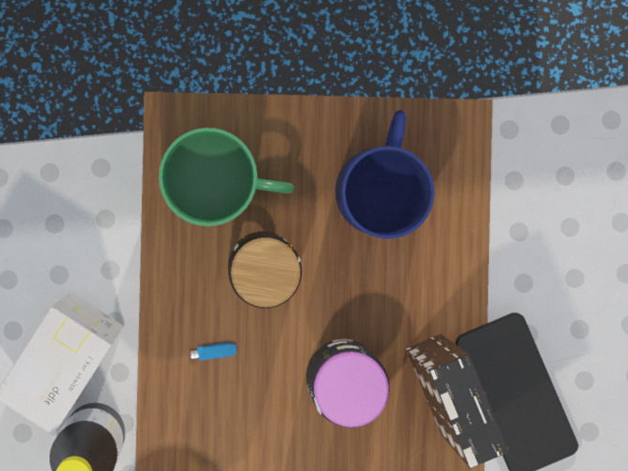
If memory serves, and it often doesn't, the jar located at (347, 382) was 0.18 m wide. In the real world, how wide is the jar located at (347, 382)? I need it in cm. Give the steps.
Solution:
Distance ≈ 145.8 cm
Opposite edges: (315, 352), (377, 414)
Size in pixels = √((377 − 315)² + (414 − 352)²) = 88 px
Focal length ≈ 1570 px
Actual size = distance × size in pixels ÷ focal length = 145.8 × 88 ÷ 1570 = 8.2 cm
